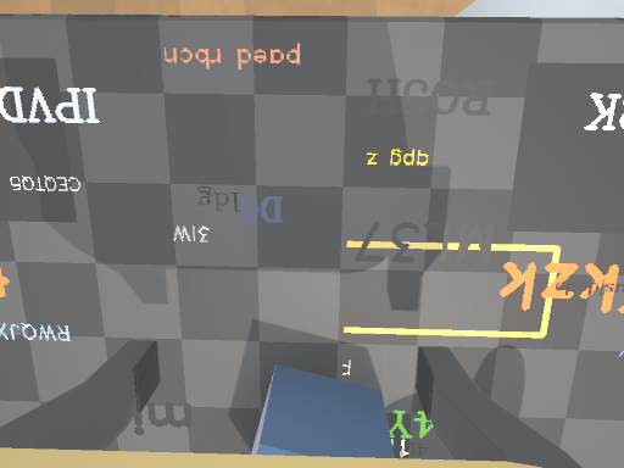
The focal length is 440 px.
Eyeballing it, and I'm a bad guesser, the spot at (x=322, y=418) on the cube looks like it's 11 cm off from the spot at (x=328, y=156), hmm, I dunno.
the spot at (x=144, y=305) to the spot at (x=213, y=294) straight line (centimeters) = 2.7
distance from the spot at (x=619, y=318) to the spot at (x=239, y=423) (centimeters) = 15.1
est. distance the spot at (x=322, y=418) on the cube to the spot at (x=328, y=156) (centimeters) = 8.9
